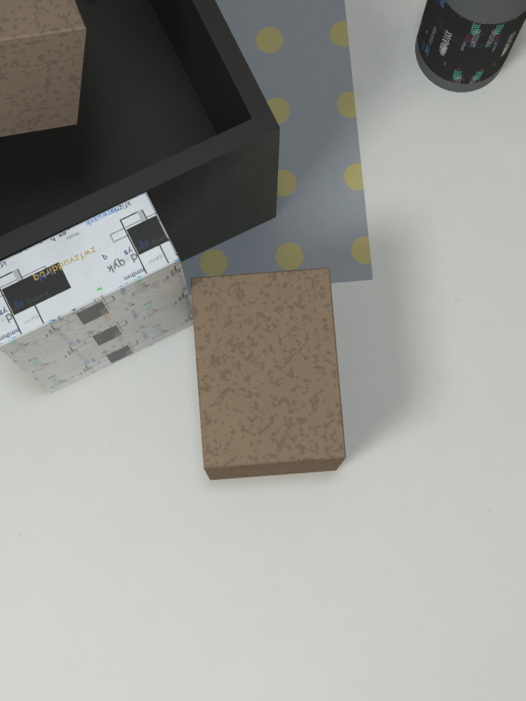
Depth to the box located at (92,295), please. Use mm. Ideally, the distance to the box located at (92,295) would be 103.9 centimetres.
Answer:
648 mm
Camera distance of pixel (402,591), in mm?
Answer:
796 mm
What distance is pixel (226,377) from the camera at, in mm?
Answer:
718 mm
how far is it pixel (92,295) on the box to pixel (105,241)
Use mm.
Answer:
27 mm
